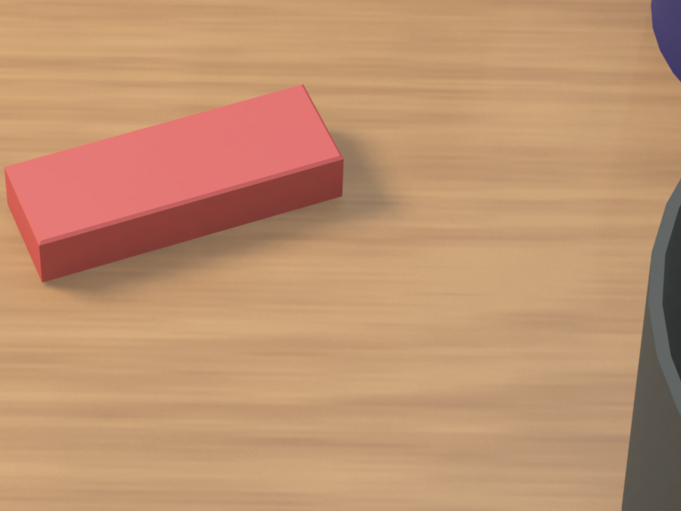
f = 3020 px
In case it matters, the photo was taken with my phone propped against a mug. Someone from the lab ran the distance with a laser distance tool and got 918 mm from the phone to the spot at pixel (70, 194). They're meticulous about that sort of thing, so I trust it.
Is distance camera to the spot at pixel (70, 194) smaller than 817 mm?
no
